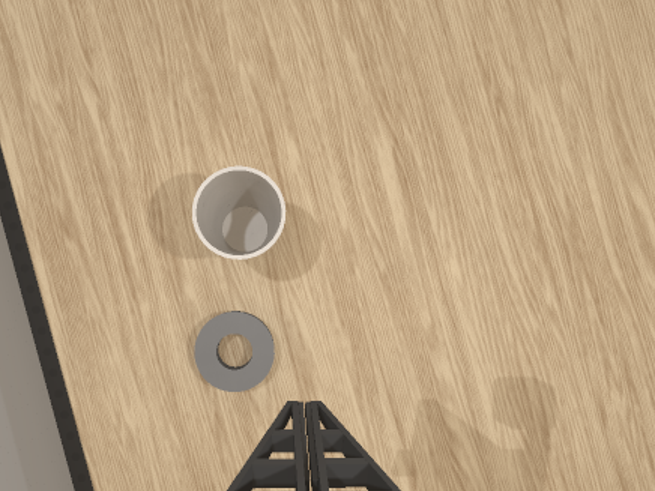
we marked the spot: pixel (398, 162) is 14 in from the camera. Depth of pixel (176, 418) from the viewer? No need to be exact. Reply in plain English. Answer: That's 13 in.
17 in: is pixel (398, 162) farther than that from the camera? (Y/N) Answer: N
